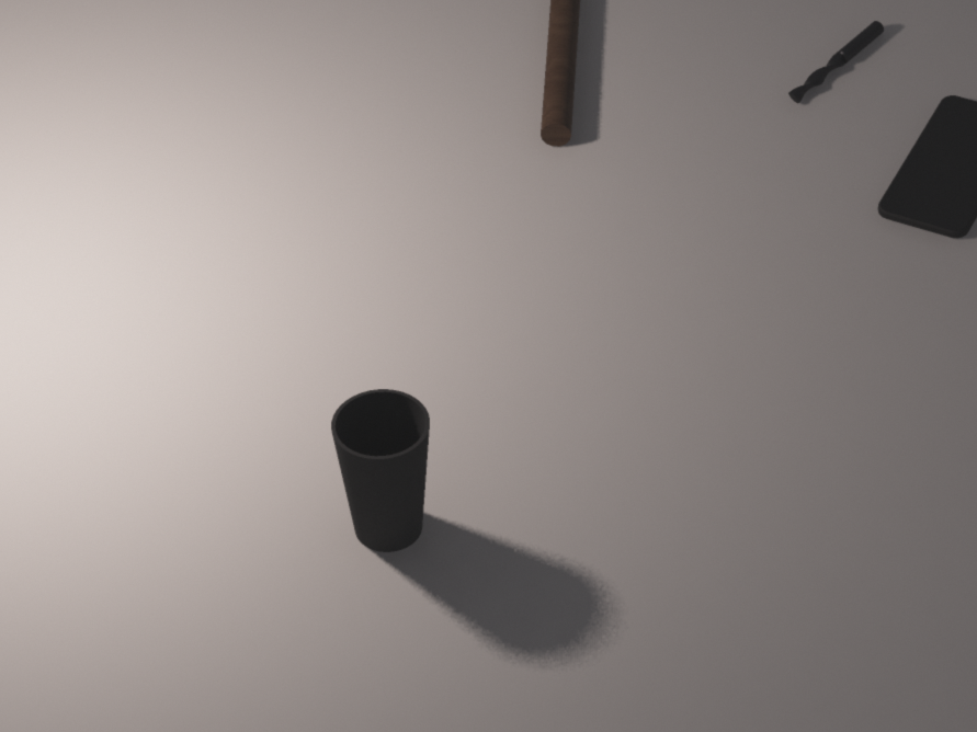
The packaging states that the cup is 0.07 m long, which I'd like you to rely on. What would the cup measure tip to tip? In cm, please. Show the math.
Real span = 7.0 cm (as stated)
There's nothing to calculate: the length is 7.0 cm.
